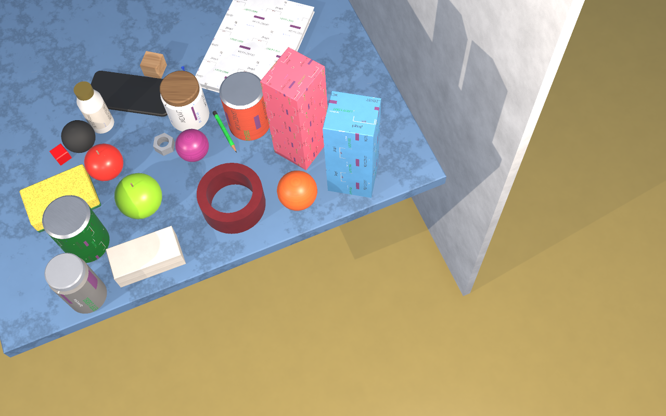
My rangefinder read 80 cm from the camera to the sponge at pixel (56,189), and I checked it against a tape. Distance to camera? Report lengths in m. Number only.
0.8

